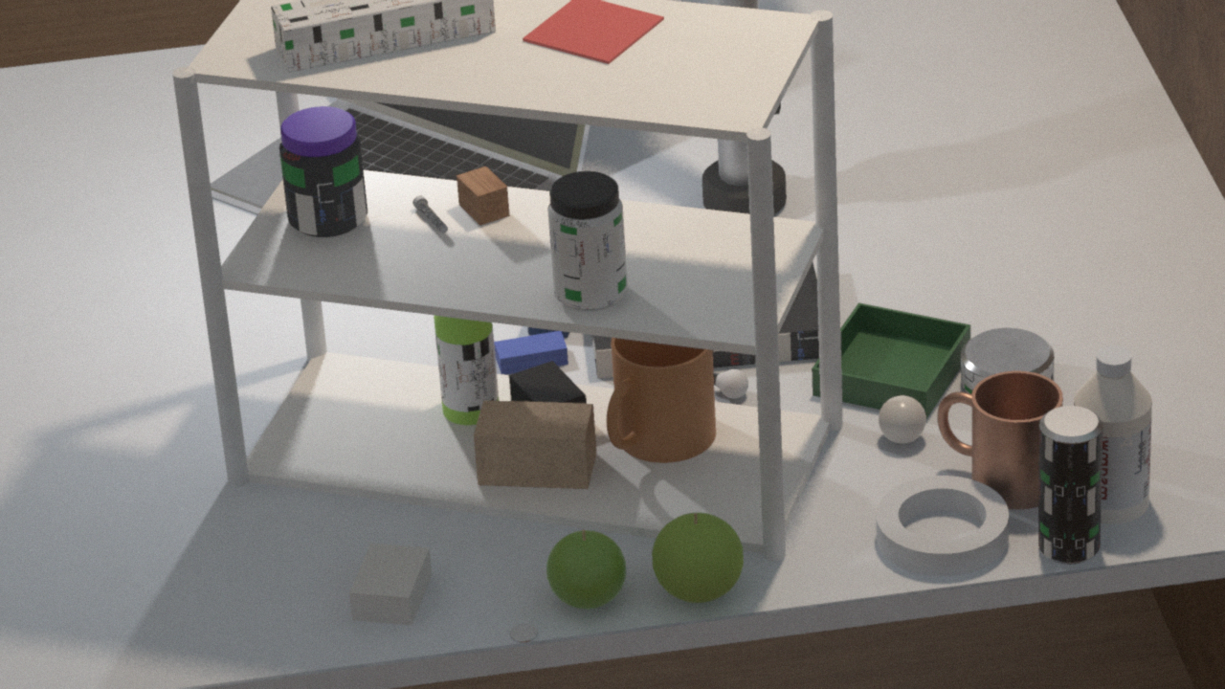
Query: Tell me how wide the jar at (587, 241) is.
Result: 6 centimeters
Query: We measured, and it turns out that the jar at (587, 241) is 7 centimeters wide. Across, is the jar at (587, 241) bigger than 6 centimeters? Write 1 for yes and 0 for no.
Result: 1
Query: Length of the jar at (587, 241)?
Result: 13 centimeters
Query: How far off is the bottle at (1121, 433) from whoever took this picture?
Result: 365 centimeters
